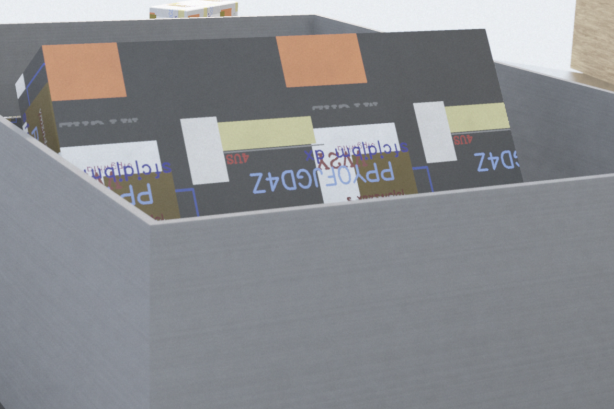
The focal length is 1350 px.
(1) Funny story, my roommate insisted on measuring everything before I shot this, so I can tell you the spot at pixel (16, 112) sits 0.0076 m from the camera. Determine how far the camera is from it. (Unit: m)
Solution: I think there's been a mix-up: it looks like 1.125 m, not 0.0076 m.
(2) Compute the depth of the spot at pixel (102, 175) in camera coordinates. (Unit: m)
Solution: roughly 0.754 m
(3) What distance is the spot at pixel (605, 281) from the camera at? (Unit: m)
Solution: roughly 0.672 m
